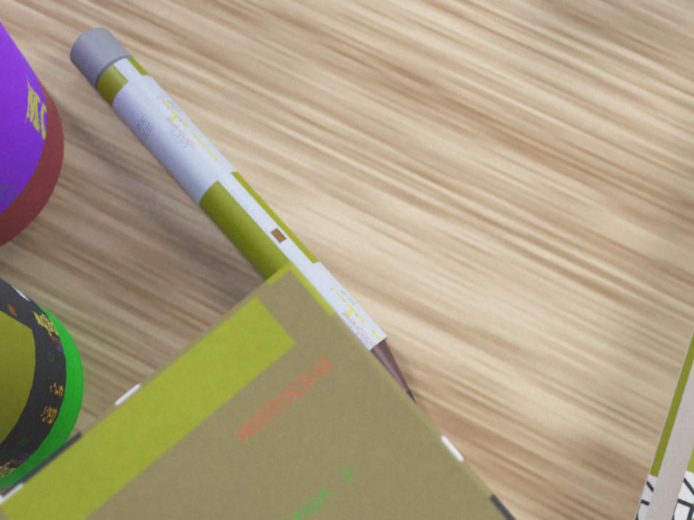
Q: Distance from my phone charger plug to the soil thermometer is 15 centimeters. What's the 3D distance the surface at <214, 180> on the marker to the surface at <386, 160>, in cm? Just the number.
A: 4.5
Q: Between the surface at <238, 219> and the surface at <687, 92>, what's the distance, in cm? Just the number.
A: 12.2
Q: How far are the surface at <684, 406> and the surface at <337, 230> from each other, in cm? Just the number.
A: 9.2
